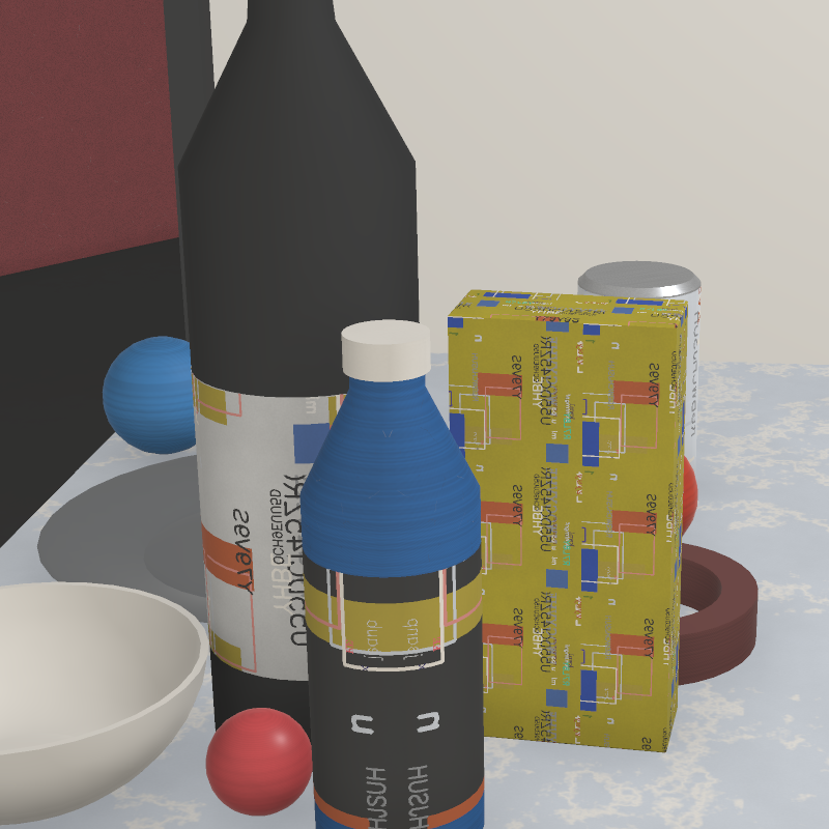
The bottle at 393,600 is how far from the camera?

~611 mm

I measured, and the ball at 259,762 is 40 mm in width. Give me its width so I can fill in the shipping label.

40 mm

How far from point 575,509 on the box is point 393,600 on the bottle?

~115 mm

